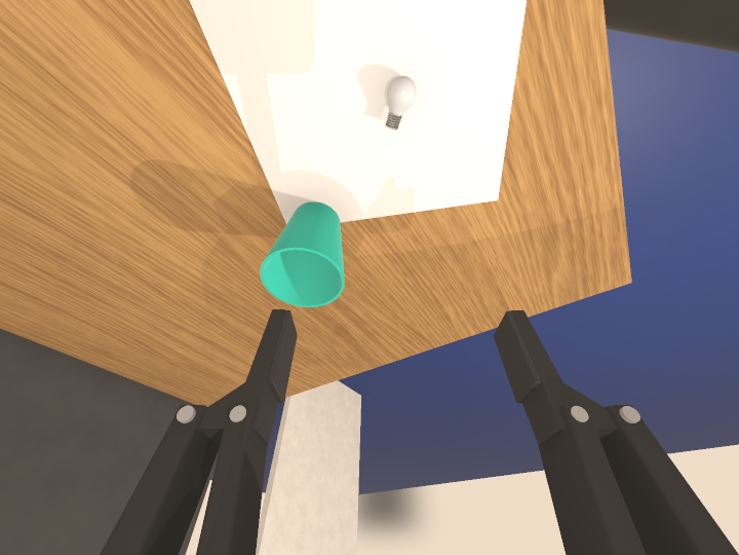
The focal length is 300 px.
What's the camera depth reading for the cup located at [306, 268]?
37.9 cm
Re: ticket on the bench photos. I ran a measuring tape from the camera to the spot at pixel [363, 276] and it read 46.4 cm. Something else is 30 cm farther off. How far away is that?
76.4 cm
